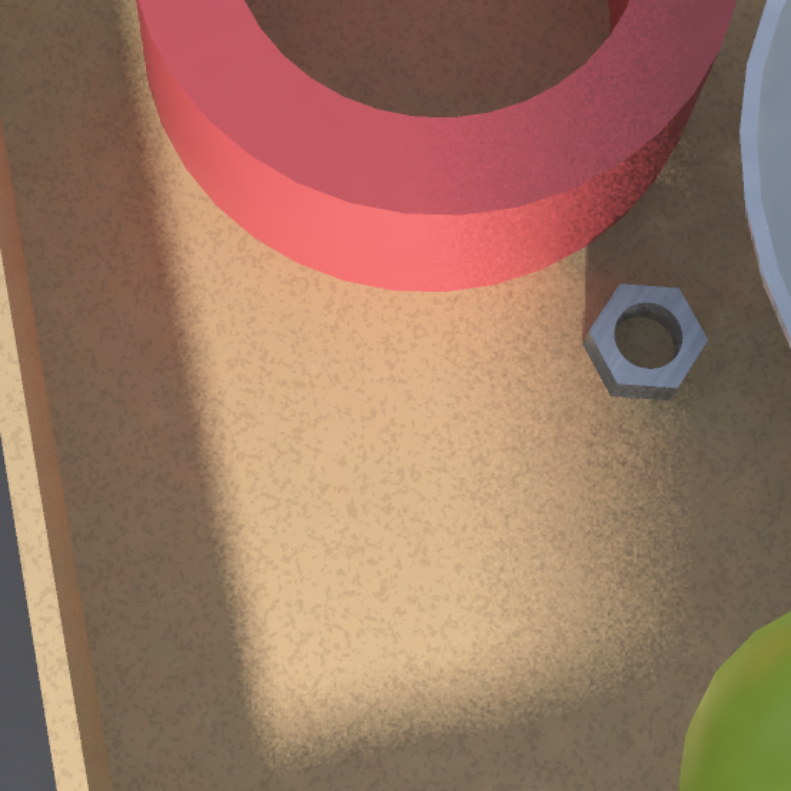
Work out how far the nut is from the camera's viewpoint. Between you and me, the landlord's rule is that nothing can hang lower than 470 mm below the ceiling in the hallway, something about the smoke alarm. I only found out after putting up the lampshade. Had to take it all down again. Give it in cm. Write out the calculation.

Actual size ≈ 1.9 cm
Opposite edges: (601, 314), (688, 369)
Apparent size = √((688 - 601)² + (369 - 314)²) = 103 px
Focal length ≈ 2430 px
Depth = focal length × actual size / apparent size = 2430 × 1.9 / 103 = 44.8 cm
